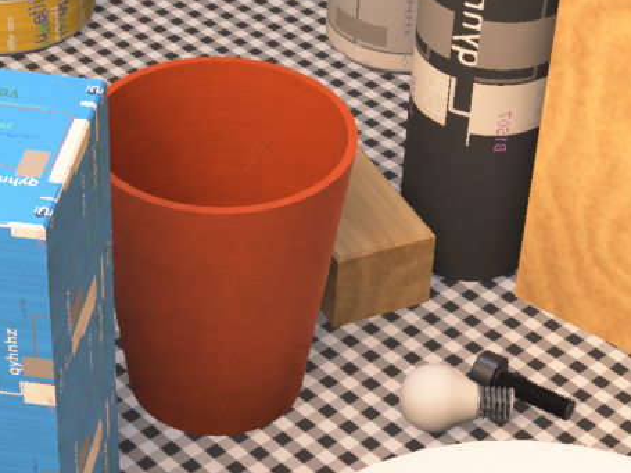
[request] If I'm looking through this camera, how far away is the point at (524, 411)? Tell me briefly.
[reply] The depth is 60 cm.
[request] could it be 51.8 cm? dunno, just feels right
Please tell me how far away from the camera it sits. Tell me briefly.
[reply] The camera is 60 cm from the point at (524, 411).
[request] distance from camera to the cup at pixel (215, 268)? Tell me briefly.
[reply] About 52.7 cm.
